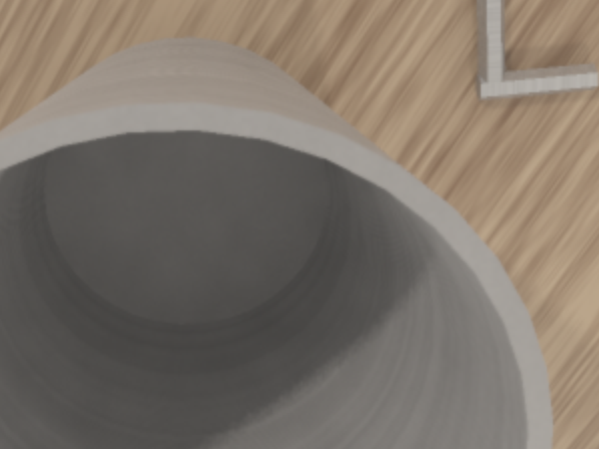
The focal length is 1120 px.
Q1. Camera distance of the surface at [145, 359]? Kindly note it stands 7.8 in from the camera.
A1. The camera is 7.8 in from the surface at [145, 359].

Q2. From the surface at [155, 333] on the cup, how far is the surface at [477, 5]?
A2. 3.2 in

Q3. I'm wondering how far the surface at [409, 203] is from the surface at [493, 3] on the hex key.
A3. 3.6 in

